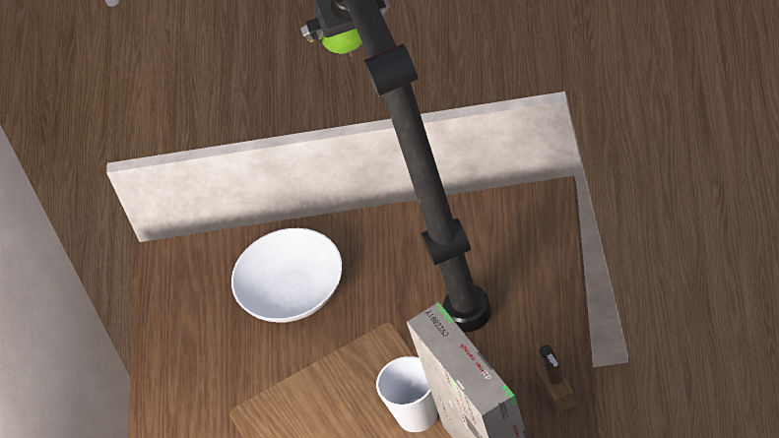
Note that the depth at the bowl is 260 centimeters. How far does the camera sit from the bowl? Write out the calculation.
Depth = 260.0 cm (from the question)
So the depth is 260.0 cm.
